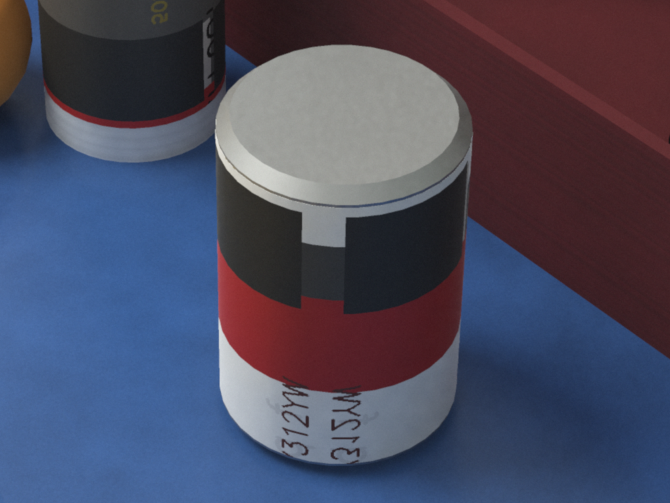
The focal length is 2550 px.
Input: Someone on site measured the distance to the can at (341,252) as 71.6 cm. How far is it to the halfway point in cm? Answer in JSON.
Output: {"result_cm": 35.8}
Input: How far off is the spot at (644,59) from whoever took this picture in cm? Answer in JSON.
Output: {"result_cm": 93.4}
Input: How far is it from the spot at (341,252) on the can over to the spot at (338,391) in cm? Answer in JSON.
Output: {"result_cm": 5.4}
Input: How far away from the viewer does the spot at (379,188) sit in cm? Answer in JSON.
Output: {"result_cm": 70.6}
